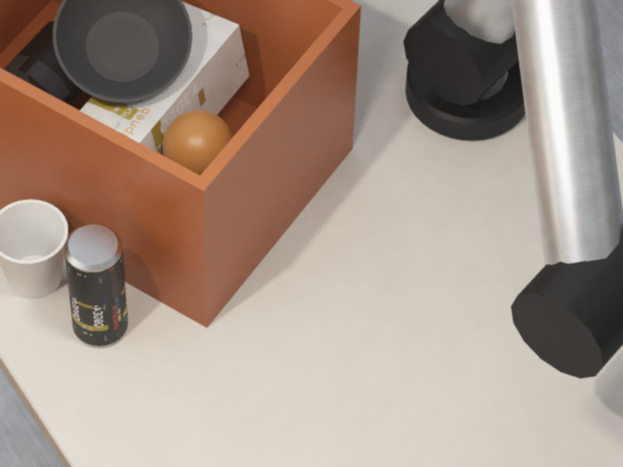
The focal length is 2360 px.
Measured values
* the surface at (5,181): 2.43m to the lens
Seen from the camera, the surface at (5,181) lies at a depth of 2.43m.
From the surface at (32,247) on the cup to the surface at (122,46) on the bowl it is 0.23m.
